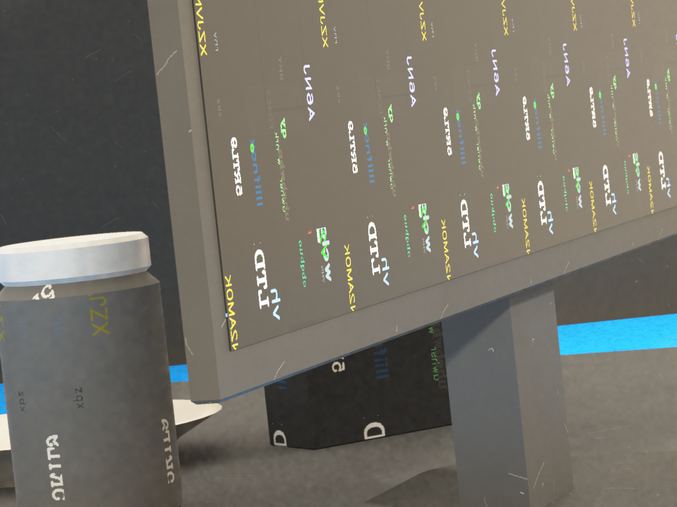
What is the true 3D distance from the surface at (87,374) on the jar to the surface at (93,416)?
1.6 centimetres
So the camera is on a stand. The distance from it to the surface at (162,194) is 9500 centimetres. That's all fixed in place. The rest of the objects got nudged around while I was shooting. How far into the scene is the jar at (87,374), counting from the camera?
108.8 centimetres
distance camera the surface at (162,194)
About 185.1 centimetres, going by the photo. Is 9500 centimetres a typo?
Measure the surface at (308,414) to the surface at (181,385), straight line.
36.8 centimetres
